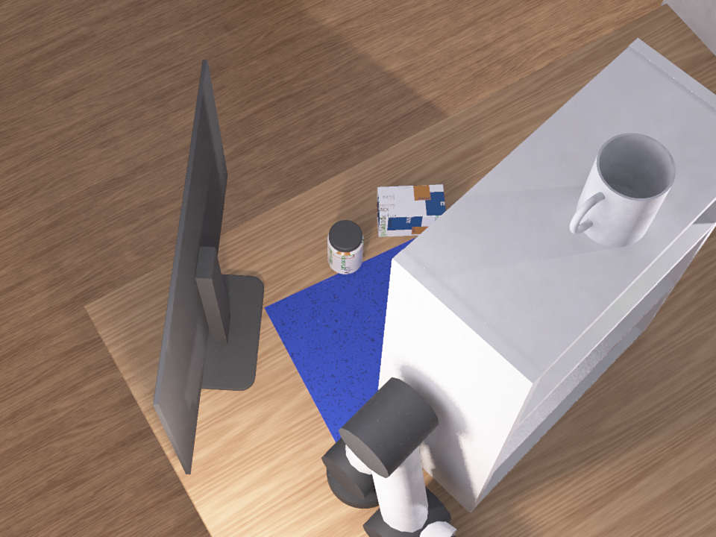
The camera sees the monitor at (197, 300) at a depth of 169 cm.
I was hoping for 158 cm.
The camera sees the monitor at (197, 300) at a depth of 169 cm.
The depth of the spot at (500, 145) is 210 cm.
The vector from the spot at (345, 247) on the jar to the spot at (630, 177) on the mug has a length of 68 cm.
